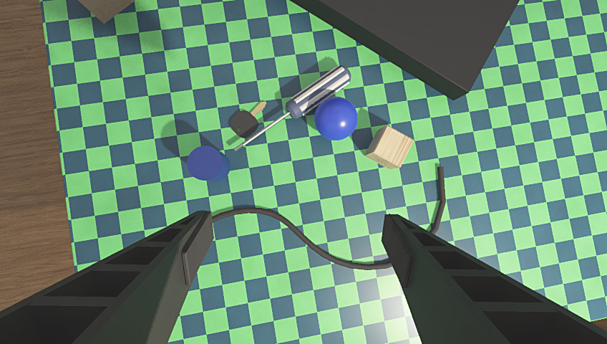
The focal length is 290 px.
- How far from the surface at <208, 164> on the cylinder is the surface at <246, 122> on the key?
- 6.5 cm.
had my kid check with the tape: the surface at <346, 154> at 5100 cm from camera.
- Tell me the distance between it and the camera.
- It looks closer to 30.7 cm, so I'd double-check that 5100 cm.
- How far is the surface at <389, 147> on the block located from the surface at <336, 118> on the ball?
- 6 cm.
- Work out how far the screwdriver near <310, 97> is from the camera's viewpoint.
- 28.7 cm.
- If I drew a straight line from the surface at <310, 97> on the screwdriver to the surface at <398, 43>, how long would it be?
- 10.2 cm.
